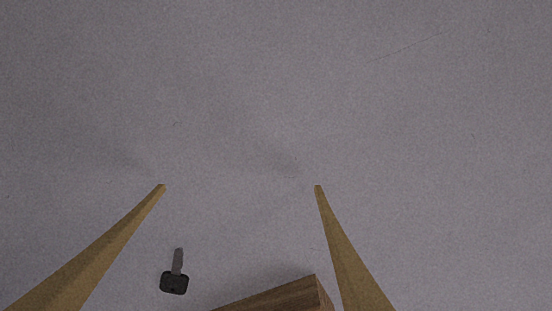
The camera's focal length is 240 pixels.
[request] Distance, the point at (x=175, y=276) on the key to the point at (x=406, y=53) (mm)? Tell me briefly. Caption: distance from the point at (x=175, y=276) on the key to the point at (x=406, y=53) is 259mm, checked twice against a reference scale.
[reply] Straight line: 259mm.
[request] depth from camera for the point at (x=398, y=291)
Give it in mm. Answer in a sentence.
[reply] The depth is 236mm.
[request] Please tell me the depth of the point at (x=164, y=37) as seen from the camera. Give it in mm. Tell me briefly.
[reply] Depth: 149mm.
